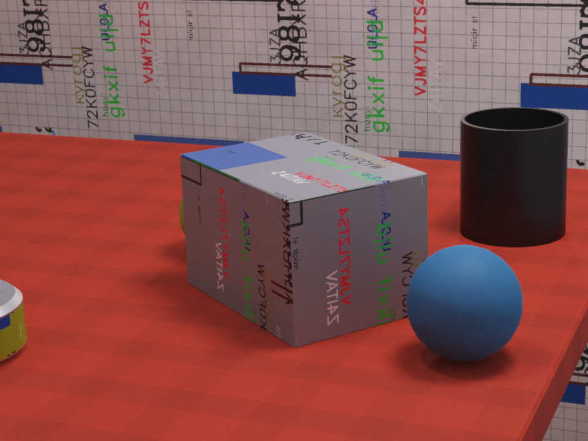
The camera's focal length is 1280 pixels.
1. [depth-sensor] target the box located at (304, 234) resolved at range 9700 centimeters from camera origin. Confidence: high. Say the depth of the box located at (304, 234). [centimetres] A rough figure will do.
It looks closer to 75 centimeters, so I'd double-check that 9700 centimeters.
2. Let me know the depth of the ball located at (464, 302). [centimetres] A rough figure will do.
Approx. 70 centimeters.
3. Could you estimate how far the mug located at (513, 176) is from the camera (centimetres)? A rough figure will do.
Approx. 91 centimeters.
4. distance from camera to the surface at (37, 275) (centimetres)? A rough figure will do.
Approx. 91 centimeters.
